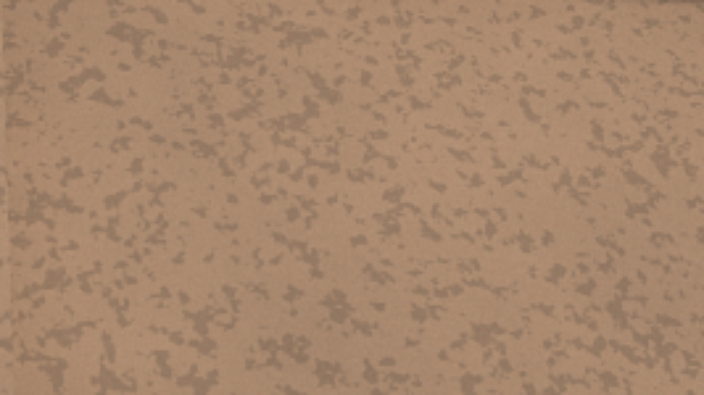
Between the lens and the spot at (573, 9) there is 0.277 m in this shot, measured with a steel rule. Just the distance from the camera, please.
0.277 m
